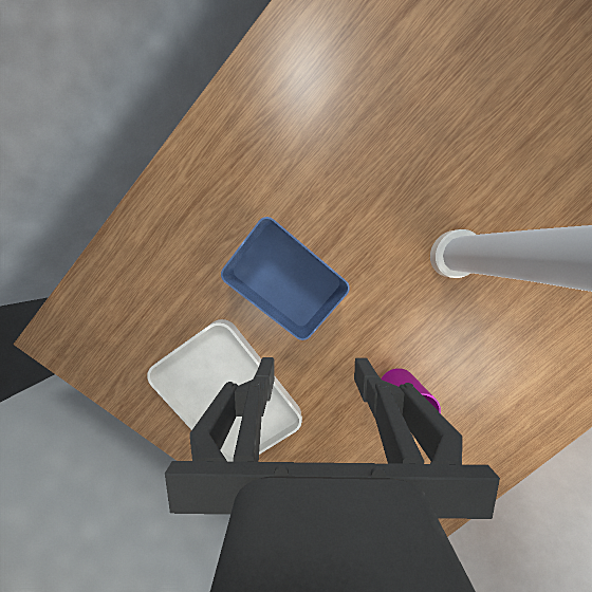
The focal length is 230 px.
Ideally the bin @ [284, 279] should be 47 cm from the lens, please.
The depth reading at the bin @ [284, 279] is 45 cm.
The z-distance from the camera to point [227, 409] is 12 cm.
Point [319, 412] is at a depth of 50 cm.
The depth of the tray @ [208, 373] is 48 cm.
